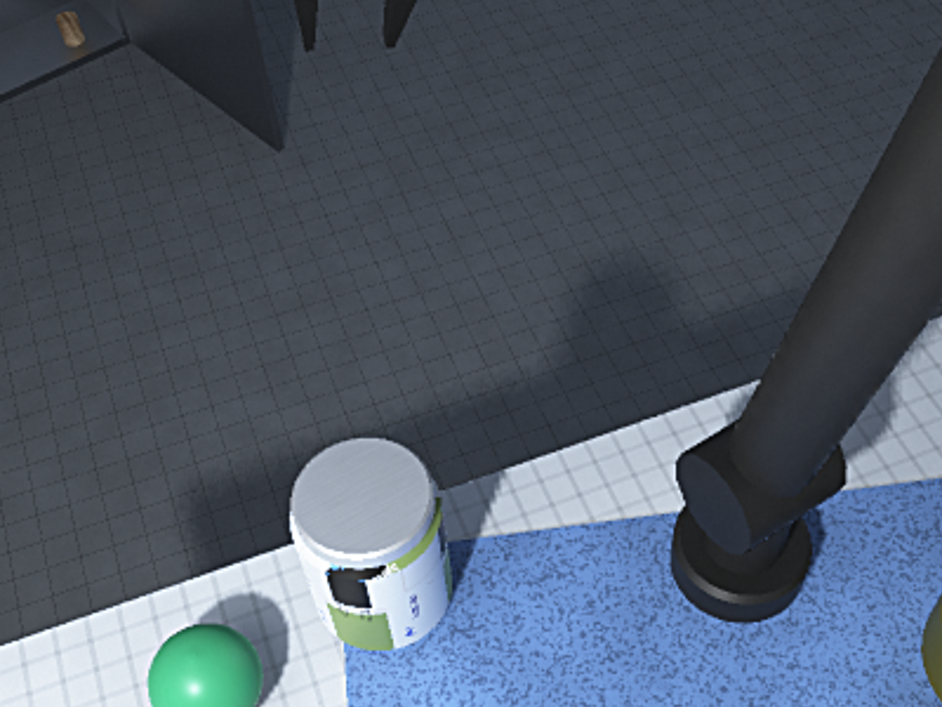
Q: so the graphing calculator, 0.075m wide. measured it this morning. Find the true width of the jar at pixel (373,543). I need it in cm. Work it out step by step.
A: Depth ≈ 69.7 cm
Endpoints: (305, 566), (443, 520)
Span in pixels = √((443 - 305)² + (566 - 520)²) = 145 px
Focal length ≈ 1210 px
Actual span = depth · span in pixels / focal length = 69.7 · 145 / 1210 = 8.4 cm
